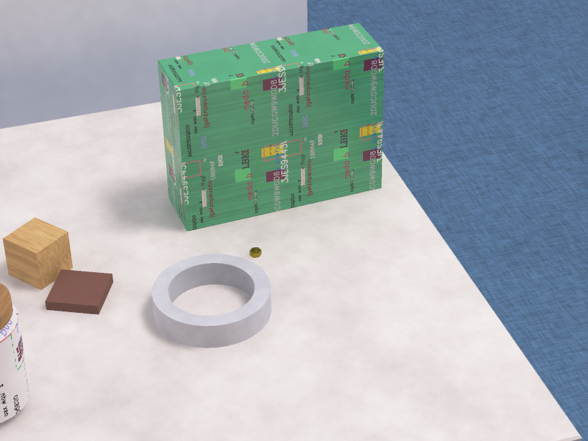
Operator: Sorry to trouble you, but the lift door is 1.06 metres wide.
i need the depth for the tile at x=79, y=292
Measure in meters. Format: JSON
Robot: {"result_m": 1.3}
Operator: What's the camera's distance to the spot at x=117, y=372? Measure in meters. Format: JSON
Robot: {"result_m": 1.23}
